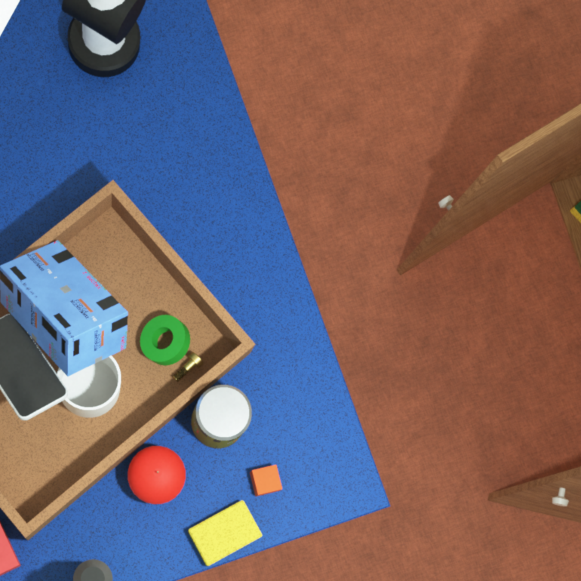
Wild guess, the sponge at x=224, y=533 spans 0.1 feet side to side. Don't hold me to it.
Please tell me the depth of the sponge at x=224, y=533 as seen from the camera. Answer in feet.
6.5 feet

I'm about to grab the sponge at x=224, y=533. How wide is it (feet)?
0.2 feet

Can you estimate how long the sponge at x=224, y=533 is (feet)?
0.3 feet

